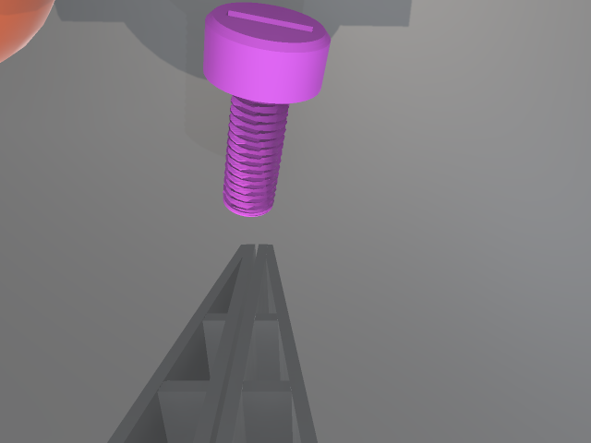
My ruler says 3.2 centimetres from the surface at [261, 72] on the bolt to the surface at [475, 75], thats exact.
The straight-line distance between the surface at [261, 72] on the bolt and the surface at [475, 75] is 3.2 centimetres.
